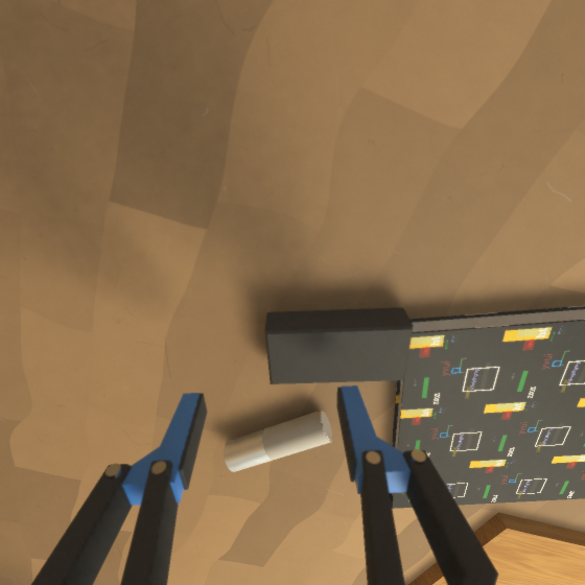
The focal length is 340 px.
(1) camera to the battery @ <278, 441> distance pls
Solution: 0.197 m.
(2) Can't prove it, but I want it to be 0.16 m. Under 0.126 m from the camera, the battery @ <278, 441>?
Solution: No.
